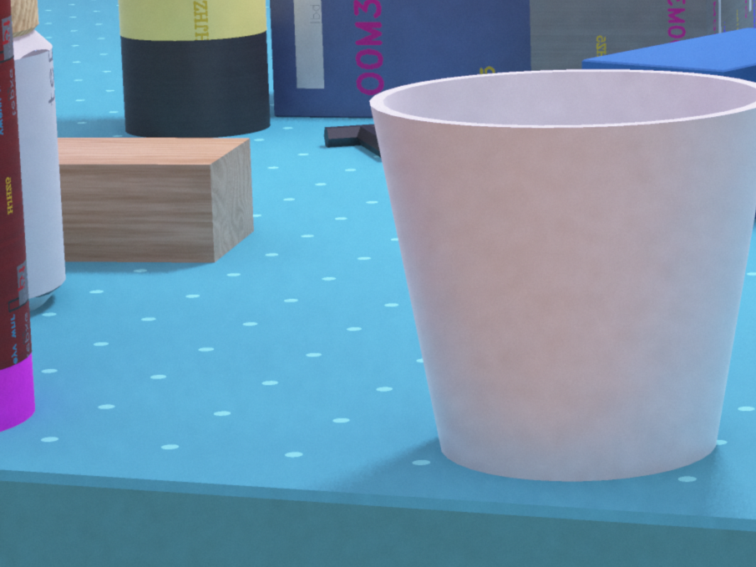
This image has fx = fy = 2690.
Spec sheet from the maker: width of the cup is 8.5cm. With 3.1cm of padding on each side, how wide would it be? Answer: 14.7cm
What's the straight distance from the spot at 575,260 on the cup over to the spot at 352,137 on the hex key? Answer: 55cm
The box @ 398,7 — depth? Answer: 125.1cm
